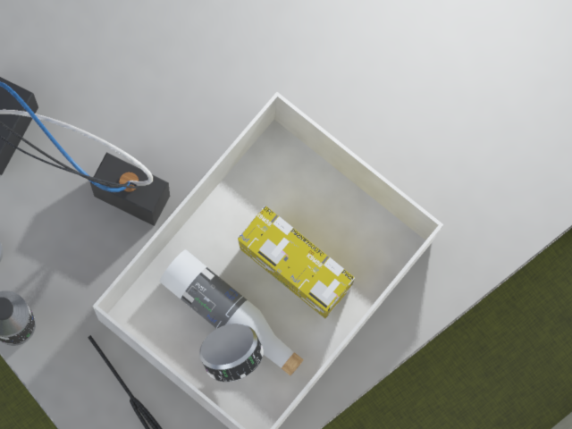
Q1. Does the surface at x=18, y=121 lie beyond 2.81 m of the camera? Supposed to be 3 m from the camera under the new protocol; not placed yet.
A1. nope

